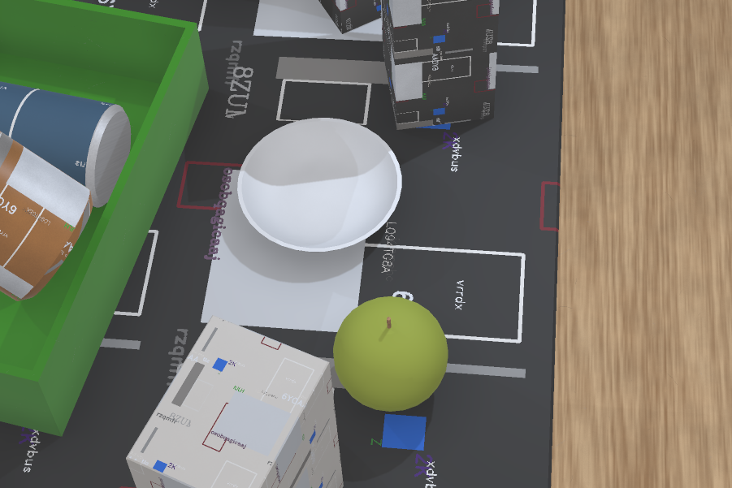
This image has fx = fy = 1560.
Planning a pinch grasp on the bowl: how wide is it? ~0.114 m.
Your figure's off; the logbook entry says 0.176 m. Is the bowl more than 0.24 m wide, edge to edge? No.
